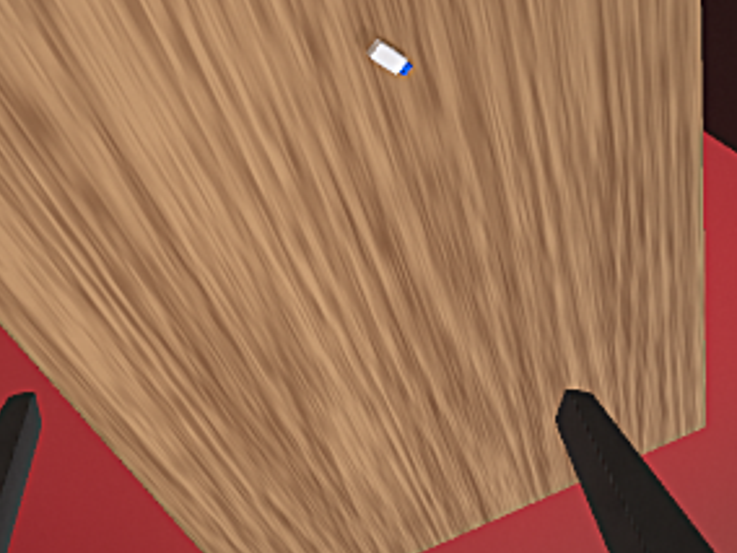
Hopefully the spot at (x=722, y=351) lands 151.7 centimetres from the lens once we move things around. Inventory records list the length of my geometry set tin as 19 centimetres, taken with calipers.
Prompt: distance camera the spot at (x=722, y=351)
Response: Roughly 207.7 centimetres.

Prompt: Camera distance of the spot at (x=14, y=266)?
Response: Roughly 44.6 centimetres.

